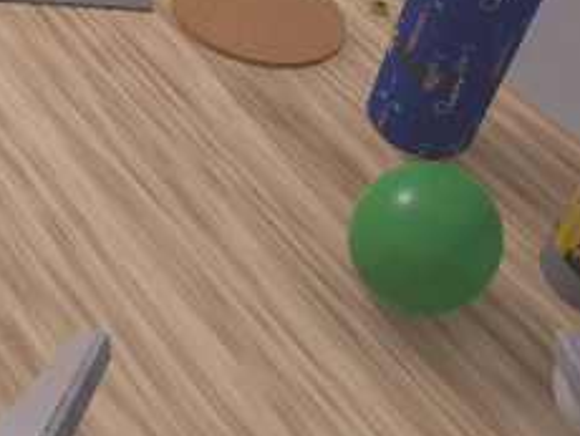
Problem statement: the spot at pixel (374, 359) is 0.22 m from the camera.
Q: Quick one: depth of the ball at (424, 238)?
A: The range from the camera to the ball at (424, 238) is 0.205 m.
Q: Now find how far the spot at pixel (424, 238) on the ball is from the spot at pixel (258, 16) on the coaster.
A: Straight-line distance, the spot at pixel (258, 16) on the coaster to the spot at pixel (424, 238) on the ball: 0.142 m.
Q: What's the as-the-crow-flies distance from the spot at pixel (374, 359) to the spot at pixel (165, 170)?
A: The straight-line distance between the spot at pixel (374, 359) and the spot at pixel (165, 170) is 0.083 m.
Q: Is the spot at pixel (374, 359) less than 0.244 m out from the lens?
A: yes
